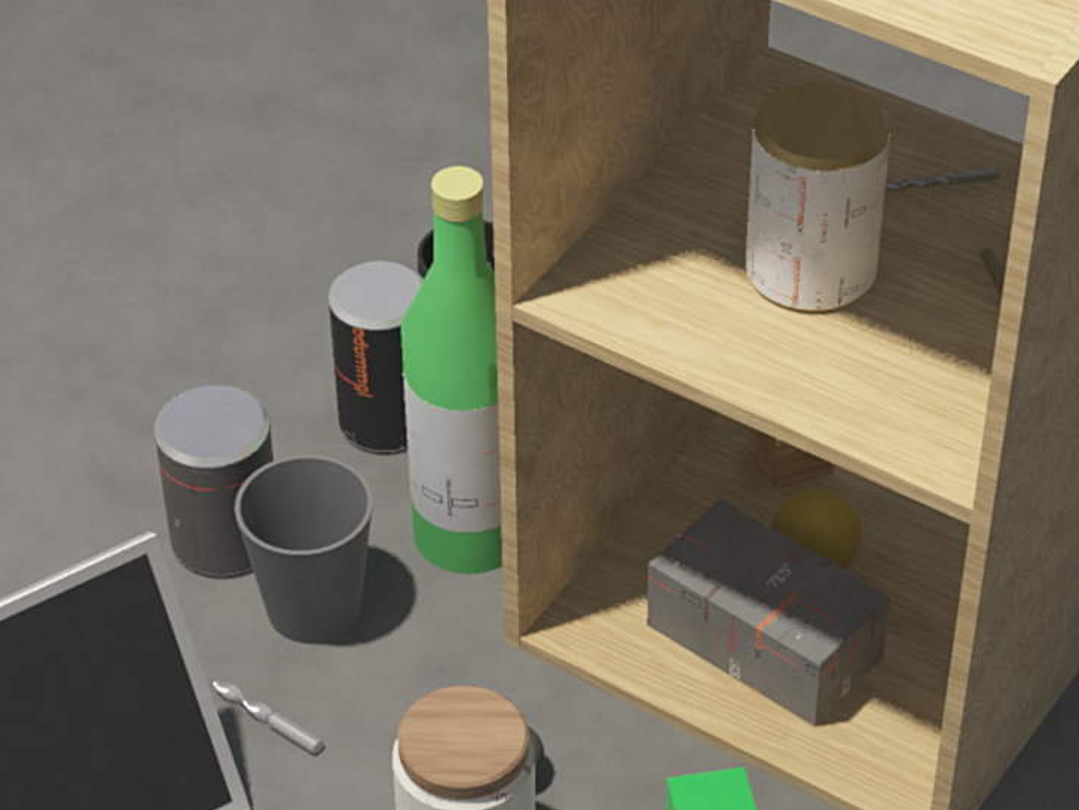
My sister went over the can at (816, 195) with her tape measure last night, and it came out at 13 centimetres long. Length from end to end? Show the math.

True size = 13.0 cm (from the question)
No estimate is needed, so the answer is 13.0 cm.
